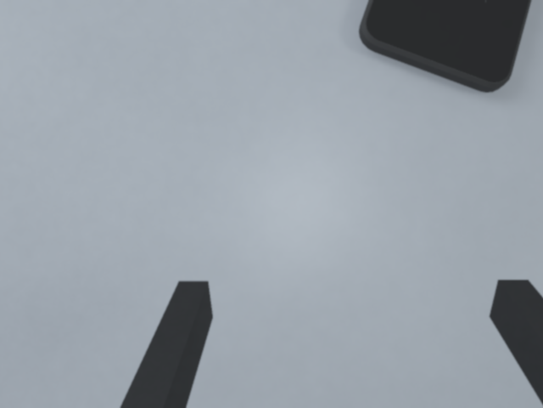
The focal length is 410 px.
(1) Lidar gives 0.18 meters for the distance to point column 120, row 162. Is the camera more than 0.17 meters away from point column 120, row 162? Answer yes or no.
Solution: yes
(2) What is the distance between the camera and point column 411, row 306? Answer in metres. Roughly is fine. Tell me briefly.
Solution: The camera is 0.17 meters from point column 411, row 306.
